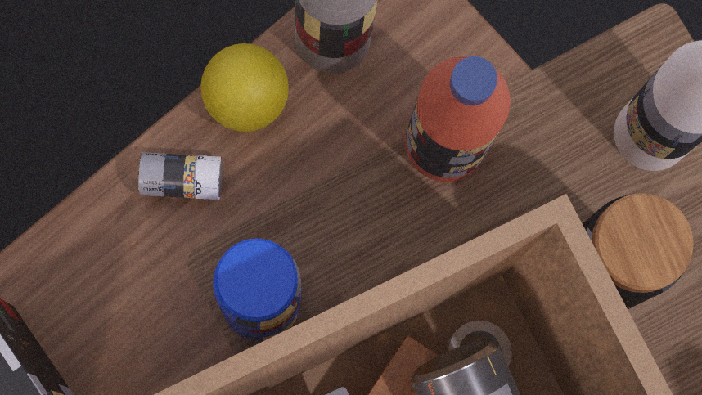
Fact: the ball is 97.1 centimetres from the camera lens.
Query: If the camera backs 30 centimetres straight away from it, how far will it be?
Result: 127.1 centimetres
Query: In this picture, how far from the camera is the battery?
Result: 99.4 centimetres
